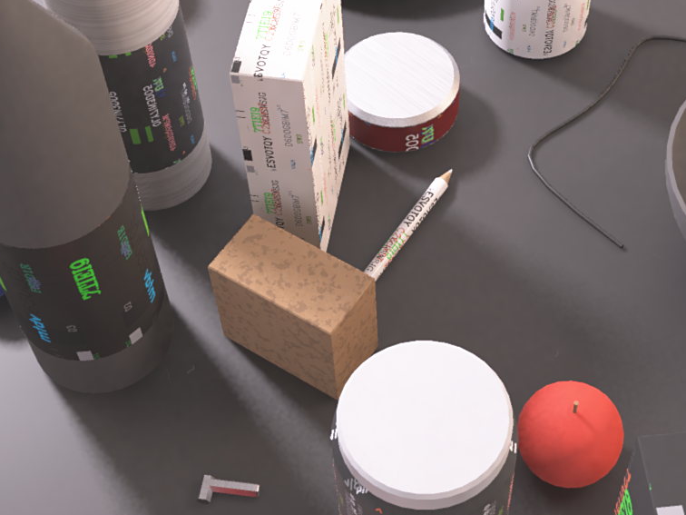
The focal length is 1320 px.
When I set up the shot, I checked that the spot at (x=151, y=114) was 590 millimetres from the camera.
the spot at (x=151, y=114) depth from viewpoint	590 millimetres
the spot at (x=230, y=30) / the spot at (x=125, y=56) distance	162 millimetres
